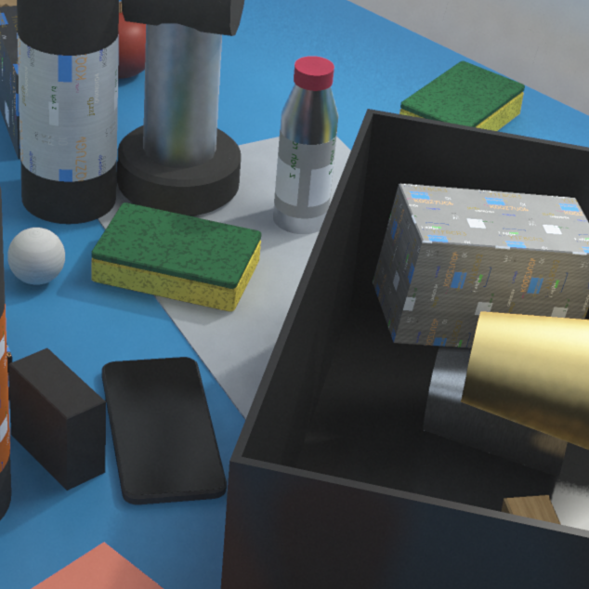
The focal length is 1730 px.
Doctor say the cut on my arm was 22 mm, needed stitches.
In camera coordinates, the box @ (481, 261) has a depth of 1087 mm.
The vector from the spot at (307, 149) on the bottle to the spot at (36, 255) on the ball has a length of 223 mm.
